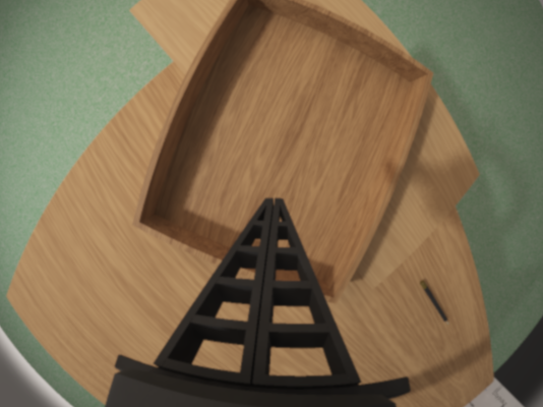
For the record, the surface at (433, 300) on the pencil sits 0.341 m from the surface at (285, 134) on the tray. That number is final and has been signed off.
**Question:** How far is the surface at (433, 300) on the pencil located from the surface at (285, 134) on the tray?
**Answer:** 0.341 m.

